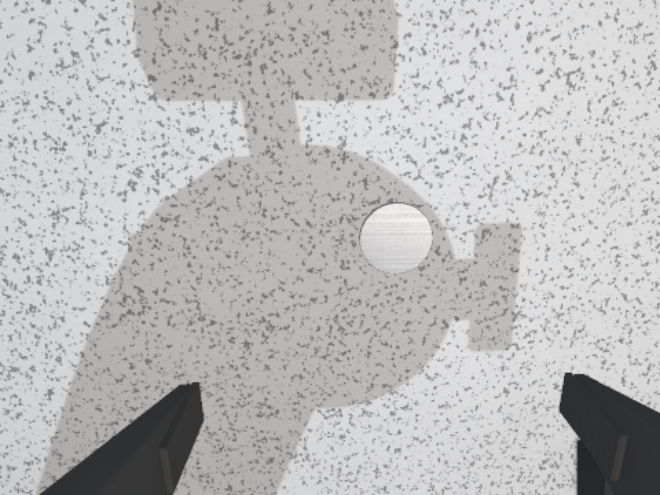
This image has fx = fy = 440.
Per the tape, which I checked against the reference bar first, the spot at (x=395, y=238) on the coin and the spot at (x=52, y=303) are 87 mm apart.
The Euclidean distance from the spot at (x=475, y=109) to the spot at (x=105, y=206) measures 90 mm.
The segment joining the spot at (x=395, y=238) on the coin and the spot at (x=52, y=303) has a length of 87 mm.
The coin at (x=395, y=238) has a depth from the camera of 107 mm.
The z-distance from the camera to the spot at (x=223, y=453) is 125 mm.
